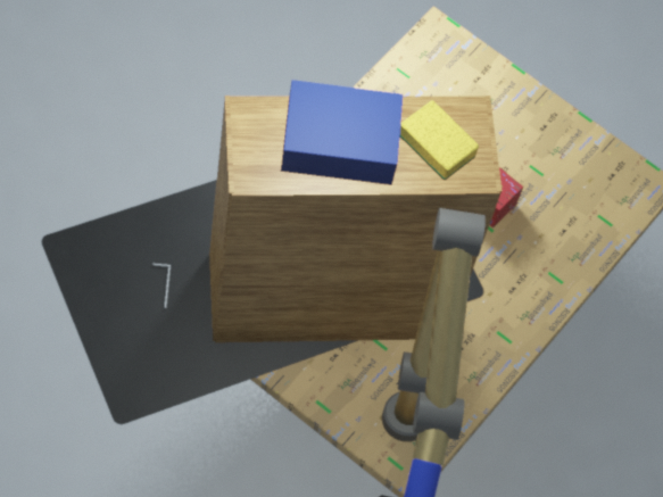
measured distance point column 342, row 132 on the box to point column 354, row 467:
1.3 m
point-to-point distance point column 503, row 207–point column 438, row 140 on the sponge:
0.55 m
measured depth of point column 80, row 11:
4.37 m
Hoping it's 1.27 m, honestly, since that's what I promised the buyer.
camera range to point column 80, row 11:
4.37 m
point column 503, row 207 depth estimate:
3.34 m
